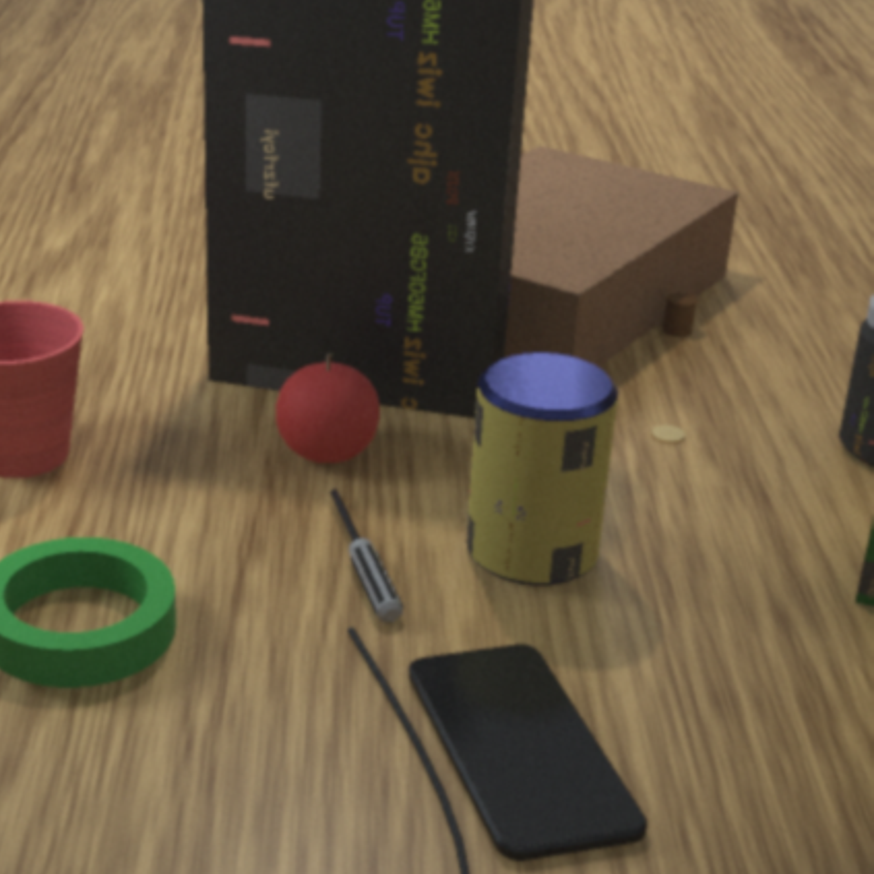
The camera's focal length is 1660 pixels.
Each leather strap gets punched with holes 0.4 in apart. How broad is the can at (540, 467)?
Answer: 2.8 in
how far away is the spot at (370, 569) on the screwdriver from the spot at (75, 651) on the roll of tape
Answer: 6.9 in
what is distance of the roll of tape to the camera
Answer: 32.7 in
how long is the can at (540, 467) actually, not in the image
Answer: 4.9 in
